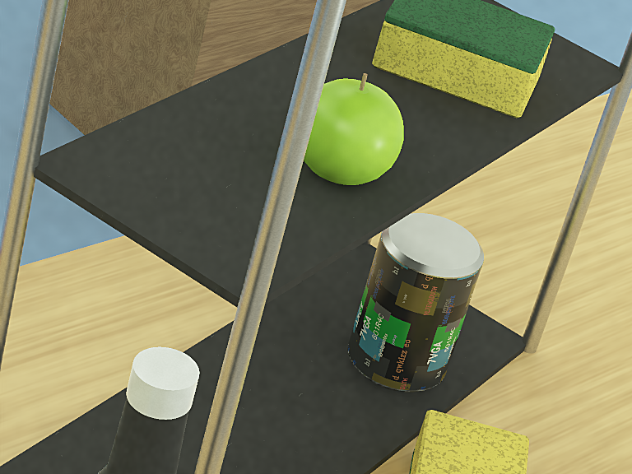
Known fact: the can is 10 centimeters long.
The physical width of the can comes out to 6 centimeters.
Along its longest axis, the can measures 10 centimeters.
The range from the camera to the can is 106 centimeters.
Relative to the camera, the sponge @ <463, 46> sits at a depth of 98 centimeters.
